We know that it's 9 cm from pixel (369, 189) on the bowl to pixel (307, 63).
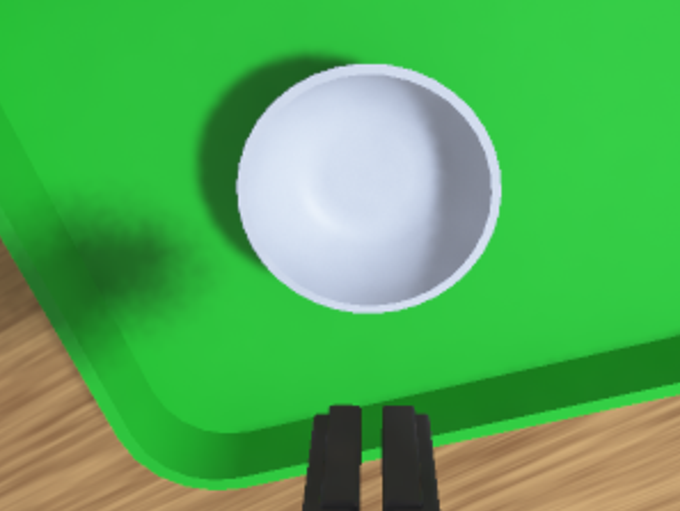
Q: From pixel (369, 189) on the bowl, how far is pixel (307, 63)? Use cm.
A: 9 cm
